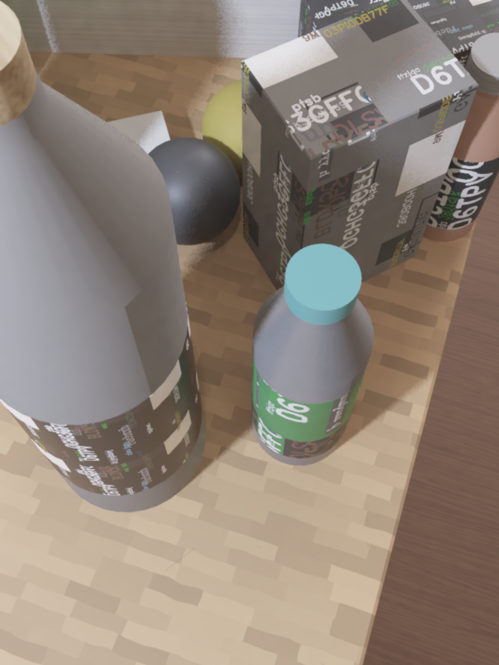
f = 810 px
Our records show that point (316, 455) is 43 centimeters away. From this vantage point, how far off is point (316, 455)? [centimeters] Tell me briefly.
I'll go with the given 43 cm.
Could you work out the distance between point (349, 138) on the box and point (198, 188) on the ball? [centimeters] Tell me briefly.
12.5 cm
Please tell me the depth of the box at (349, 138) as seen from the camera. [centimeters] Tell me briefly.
That's 34.8 cm.
